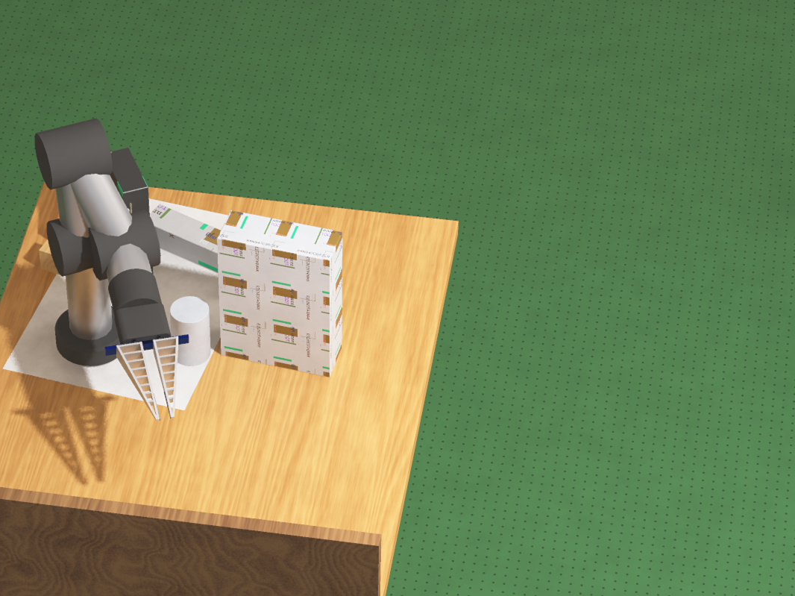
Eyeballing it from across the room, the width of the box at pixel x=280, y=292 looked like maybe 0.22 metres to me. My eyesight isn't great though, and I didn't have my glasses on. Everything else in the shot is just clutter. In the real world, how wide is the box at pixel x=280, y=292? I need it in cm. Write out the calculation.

Depth ≈ 408.1 cm
Endpoints: (218, 281), (341, 305)
Size in the image = √((341 - 218)² + (305 - 281)²) = 125 px
Focal length ≈ 2890 px
Actual size = depth · size in the image / focal length = 408.1 · 125 / 2890 = 17.7 cm
